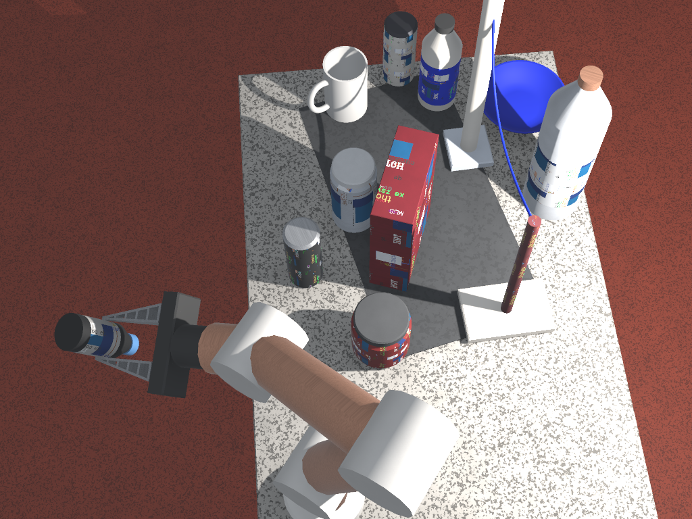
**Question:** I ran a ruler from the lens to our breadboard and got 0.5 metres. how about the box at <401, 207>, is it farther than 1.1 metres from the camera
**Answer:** yes

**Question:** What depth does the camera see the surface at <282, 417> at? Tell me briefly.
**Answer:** Roughly 1.4 metres.

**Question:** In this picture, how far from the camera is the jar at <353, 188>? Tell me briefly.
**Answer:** About 1.4 metres.

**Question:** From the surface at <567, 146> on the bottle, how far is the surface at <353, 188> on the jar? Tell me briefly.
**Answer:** It's about 0.3 metres.

